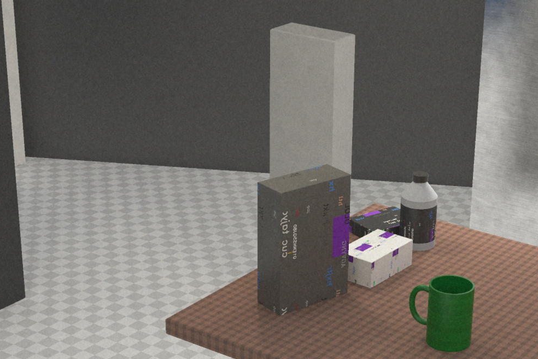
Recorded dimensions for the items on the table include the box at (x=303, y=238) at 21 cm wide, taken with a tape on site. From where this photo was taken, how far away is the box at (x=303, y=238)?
269 cm
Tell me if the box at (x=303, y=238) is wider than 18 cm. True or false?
True
